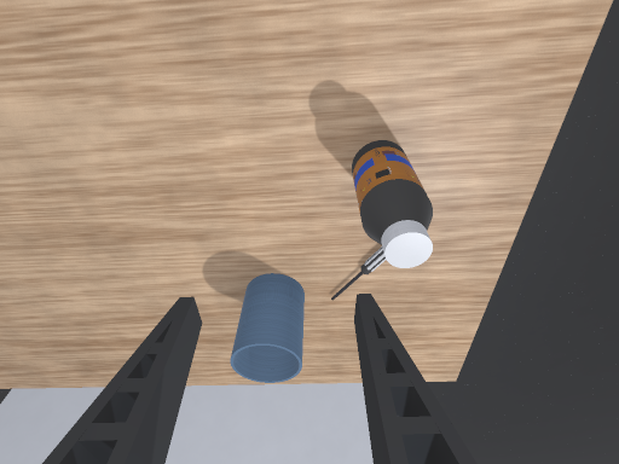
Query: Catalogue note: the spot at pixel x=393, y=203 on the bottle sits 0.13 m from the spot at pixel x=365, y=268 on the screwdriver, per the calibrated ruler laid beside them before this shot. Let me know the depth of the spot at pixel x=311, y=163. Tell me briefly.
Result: 0.243 m from the camera.
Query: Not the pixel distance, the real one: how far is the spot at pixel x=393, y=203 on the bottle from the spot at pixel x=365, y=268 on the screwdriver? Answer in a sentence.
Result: I get 0.13 m.
